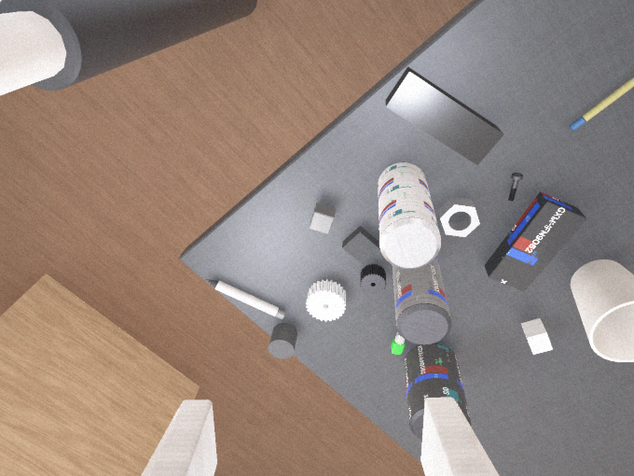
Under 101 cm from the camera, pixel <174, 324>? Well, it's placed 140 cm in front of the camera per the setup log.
no
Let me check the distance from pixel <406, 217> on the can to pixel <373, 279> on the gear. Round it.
15 cm
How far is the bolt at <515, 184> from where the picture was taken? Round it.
38 cm
